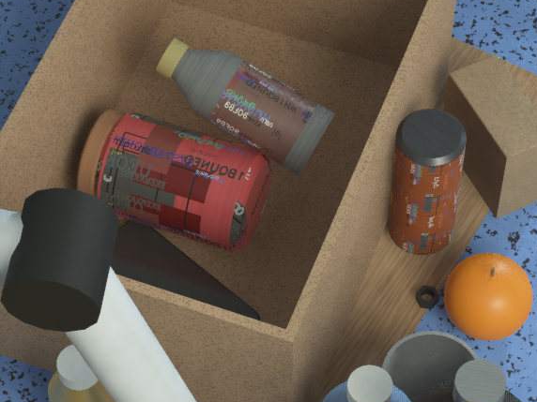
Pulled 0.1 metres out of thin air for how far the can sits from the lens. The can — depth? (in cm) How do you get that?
Physical span: about 5.2 cm
Endpoints: (392, 177), (459, 186)
Apparent span = sqrt((459 - 392)^2 + (186 - 177)^2) = 68 px
Focal length: about 1860 px
Depth = focal length * physical span / apparent span = 1860 * 5.2 / 68 = 142.2 cm
